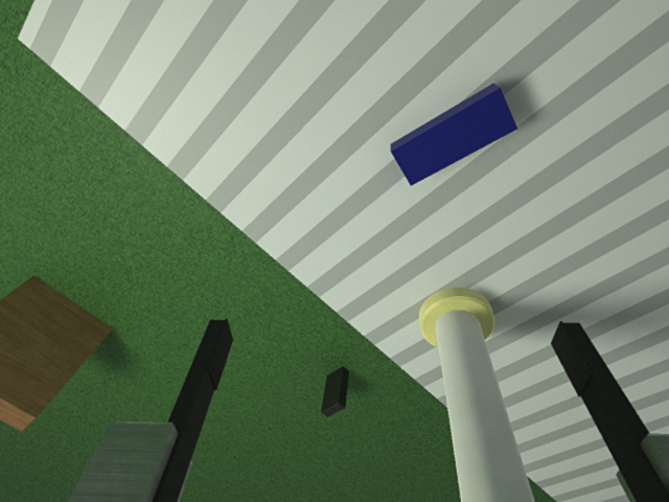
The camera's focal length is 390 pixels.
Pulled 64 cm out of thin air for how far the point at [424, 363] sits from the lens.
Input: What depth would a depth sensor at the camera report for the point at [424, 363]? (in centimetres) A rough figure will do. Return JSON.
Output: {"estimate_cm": 55}
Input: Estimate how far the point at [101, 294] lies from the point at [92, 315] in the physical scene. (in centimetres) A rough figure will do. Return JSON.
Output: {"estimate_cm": 15}
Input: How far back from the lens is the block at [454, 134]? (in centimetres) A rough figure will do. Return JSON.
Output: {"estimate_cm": 36}
